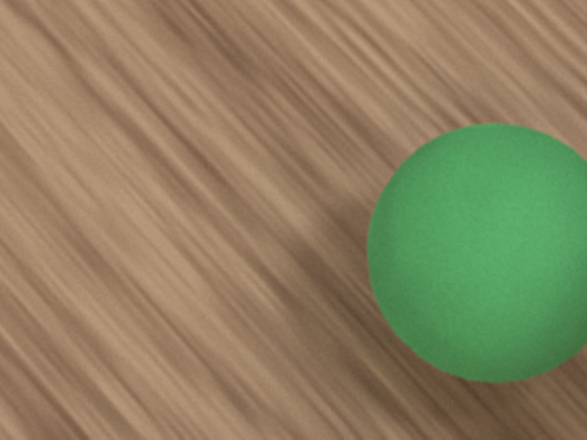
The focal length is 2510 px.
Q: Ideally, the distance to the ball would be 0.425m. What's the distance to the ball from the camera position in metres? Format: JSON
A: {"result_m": 0.525}
